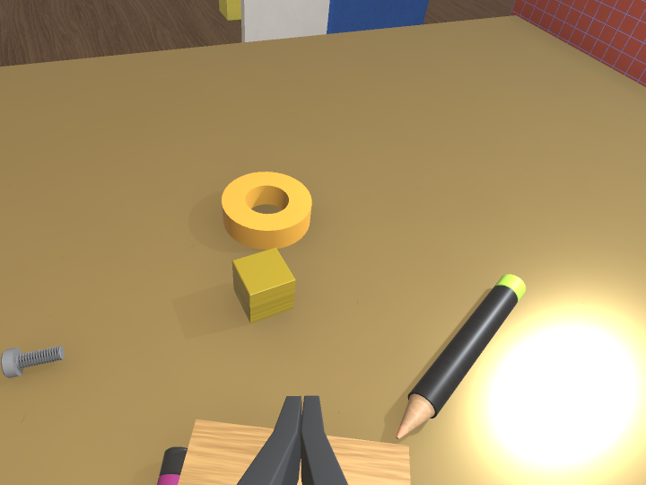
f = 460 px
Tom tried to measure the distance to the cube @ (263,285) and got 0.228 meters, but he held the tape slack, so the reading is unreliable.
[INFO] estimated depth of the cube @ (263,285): 0.272 meters.
